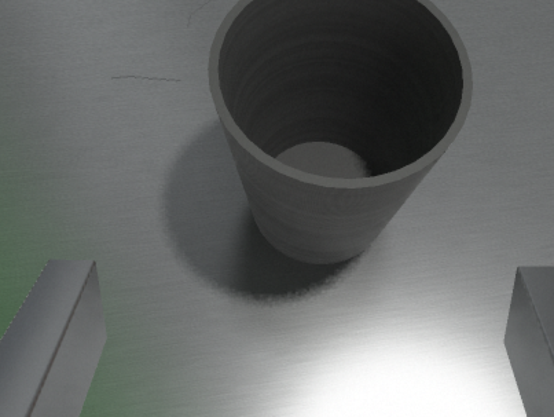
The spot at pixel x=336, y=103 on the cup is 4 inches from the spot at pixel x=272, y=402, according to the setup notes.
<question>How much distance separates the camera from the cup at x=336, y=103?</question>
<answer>10.4 inches</answer>
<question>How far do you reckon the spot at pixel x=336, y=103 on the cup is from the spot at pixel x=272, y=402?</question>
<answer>4 inches</answer>
